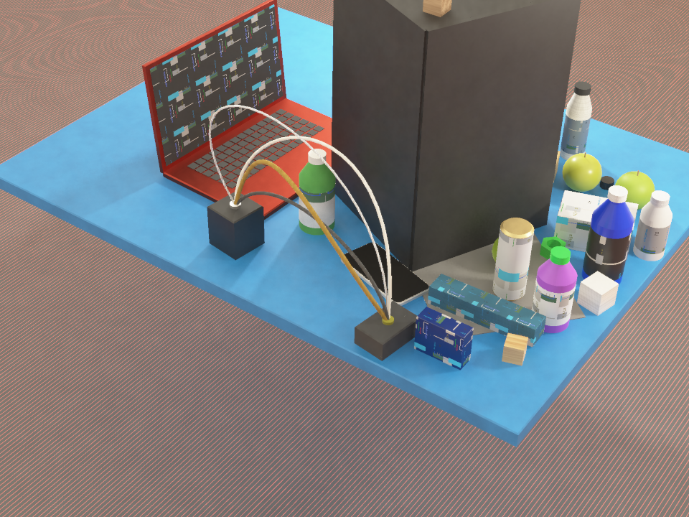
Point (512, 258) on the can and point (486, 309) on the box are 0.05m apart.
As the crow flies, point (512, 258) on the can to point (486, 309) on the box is 0.05m.
